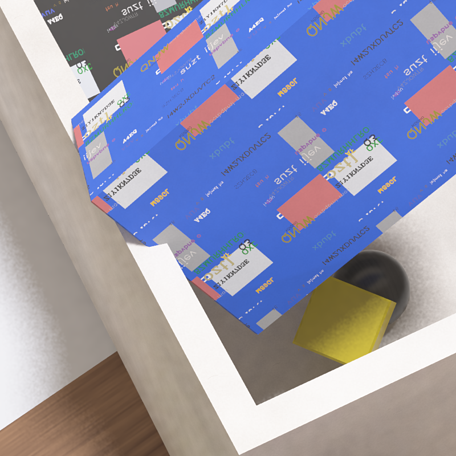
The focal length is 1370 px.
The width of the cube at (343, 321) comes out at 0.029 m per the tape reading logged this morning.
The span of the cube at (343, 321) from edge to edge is 0.029 m.
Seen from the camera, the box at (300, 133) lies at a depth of 0.399 m.
